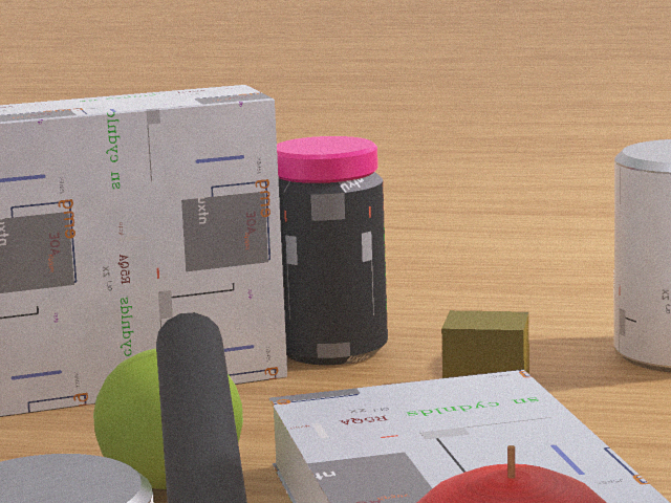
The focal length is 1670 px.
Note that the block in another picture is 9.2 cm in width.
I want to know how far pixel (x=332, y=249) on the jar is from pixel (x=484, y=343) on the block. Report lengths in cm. Measured point to point, pixel (x=332, y=249) on the jar and pixel (x=484, y=343) on the block are 10.1 cm apart.
